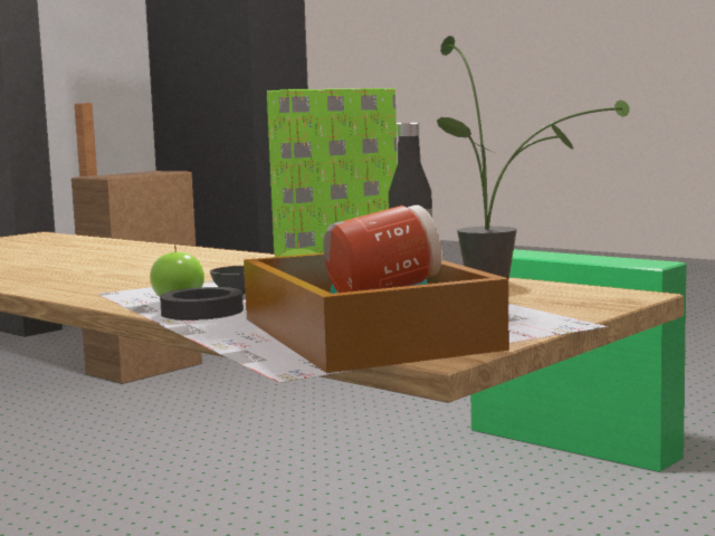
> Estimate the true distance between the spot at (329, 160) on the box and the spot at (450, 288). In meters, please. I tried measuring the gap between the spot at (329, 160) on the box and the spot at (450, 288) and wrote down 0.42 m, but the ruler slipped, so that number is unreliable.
Straight line: 0.5 m.
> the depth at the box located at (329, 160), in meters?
Looks like 1.49 m.
